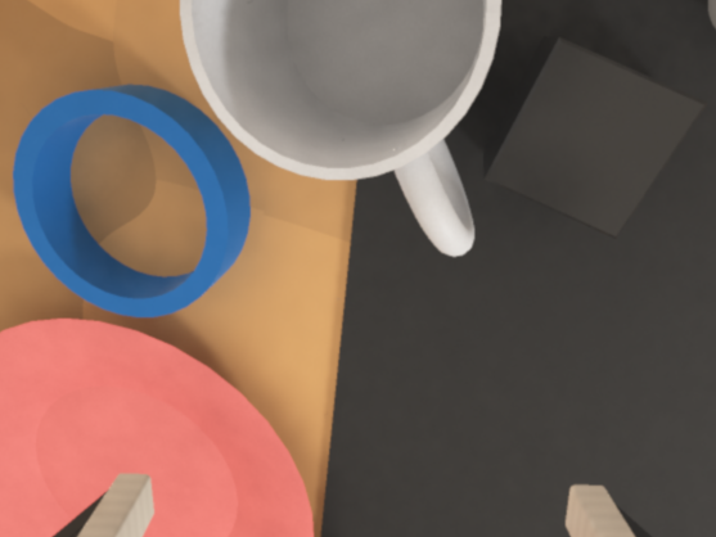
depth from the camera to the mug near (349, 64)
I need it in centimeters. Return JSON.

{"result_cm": 20.4}

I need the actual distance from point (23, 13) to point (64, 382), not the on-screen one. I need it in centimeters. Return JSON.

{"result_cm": 17.3}

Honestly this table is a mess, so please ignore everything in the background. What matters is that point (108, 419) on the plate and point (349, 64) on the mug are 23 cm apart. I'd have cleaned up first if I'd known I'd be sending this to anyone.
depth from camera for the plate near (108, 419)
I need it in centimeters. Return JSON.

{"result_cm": 31.2}

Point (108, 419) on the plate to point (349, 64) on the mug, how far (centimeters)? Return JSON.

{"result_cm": 23}

